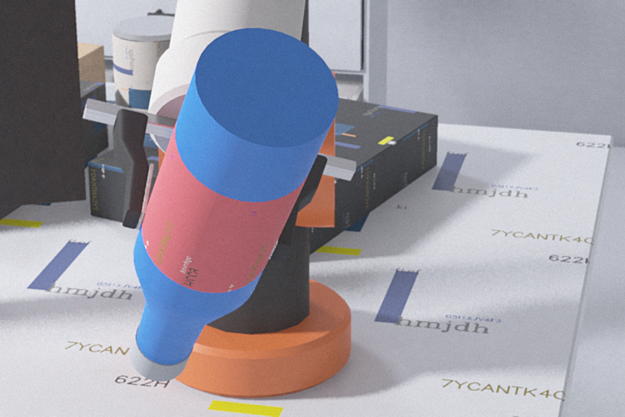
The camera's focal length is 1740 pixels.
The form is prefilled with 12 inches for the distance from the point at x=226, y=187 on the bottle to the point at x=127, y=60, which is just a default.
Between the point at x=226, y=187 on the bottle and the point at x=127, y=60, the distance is 34.5 inches.
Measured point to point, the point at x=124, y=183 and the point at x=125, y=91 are 7.1 inches apart.
